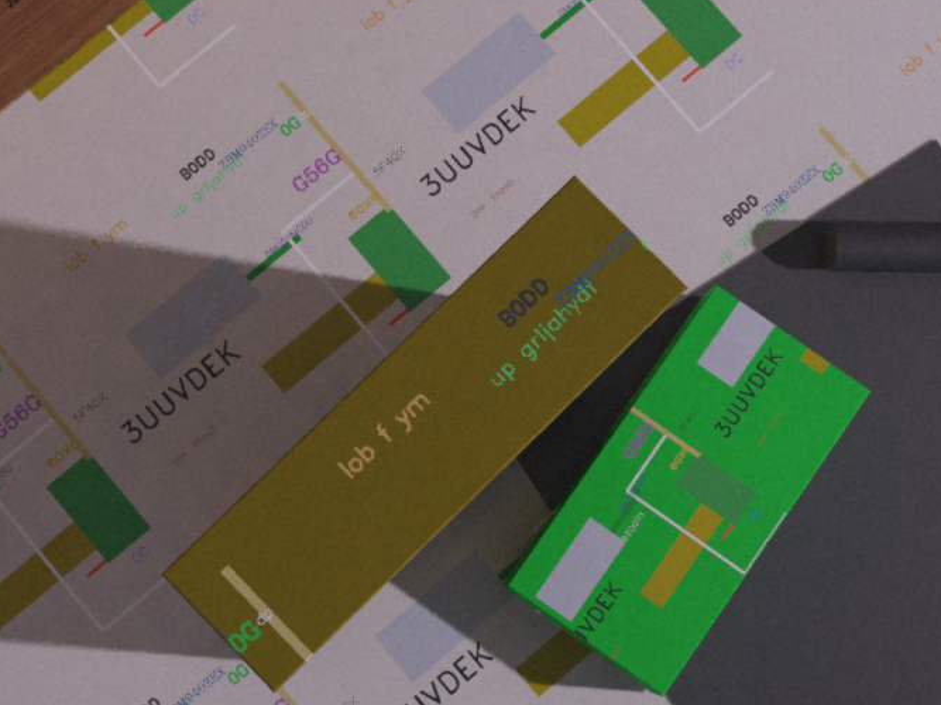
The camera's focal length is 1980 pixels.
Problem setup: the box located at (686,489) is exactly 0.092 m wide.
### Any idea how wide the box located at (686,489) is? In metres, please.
0.092

